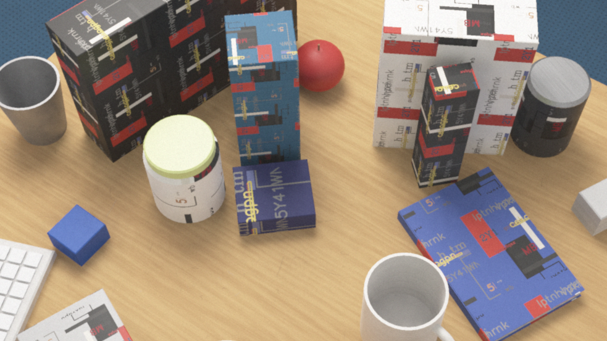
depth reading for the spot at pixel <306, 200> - 102.9 centimeters
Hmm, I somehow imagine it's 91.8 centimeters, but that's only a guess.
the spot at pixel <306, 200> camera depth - 102.9 centimeters
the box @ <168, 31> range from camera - 100.1 centimeters
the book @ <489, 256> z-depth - 100.4 centimeters
